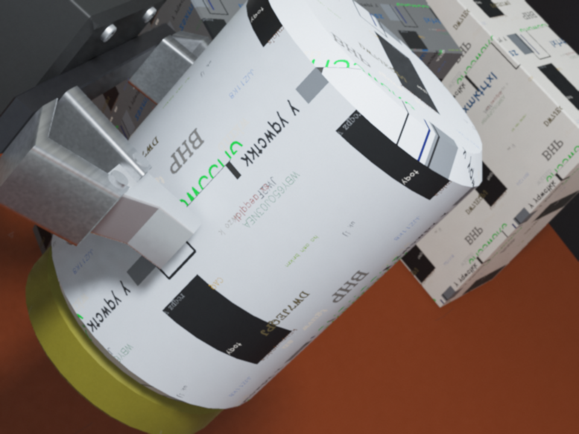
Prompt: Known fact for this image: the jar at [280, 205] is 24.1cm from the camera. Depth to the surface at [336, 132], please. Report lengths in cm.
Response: Relative to the camera, the surface at [336, 132] sits at a depth of 23.2 cm.

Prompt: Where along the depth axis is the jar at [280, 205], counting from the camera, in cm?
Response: The camera is separated from the jar at [280, 205] by 24.1 cm.

